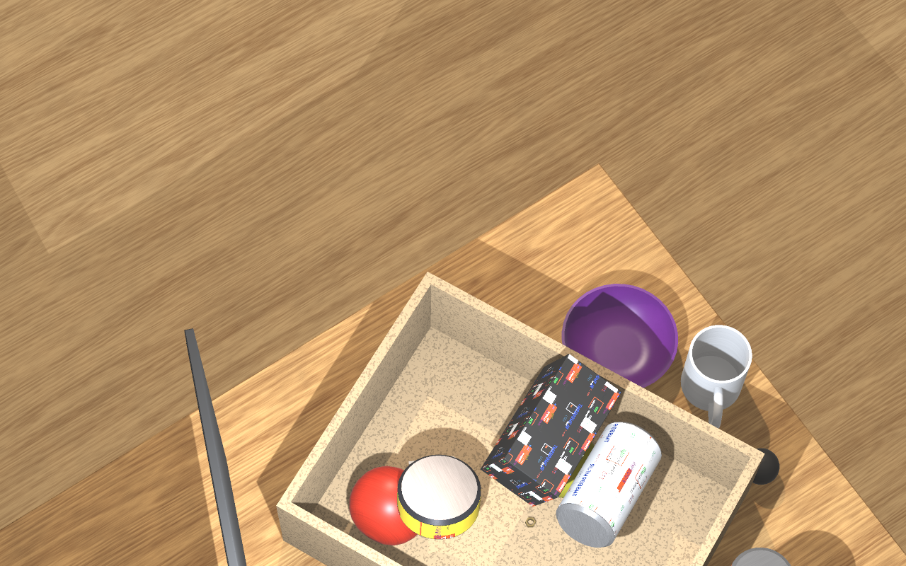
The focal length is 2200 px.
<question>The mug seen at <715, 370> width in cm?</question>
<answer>6cm</answer>
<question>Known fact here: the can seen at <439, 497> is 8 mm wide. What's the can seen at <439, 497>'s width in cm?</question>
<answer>Roughly 8cm. The 8 mm figure must have the wrong number or unit.</answer>
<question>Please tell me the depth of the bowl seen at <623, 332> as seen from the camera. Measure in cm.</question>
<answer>242cm</answer>
